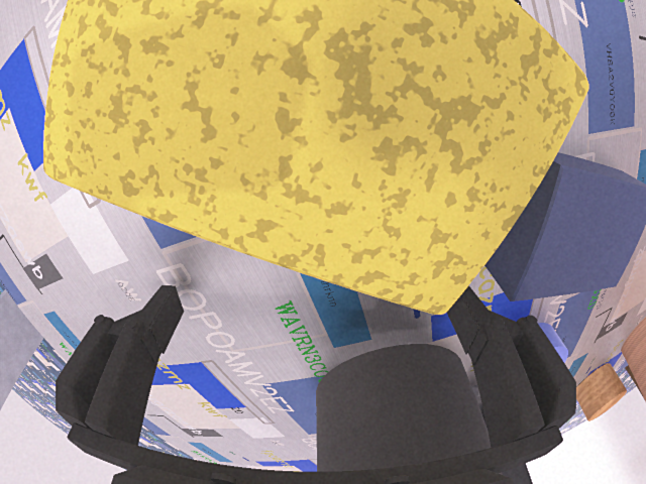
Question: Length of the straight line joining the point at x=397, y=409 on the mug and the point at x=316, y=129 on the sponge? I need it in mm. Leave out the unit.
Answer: 109

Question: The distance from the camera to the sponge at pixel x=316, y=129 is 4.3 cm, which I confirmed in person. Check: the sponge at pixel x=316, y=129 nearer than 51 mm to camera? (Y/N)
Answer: Y

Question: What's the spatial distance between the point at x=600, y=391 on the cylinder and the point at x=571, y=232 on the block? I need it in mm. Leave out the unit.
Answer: 262

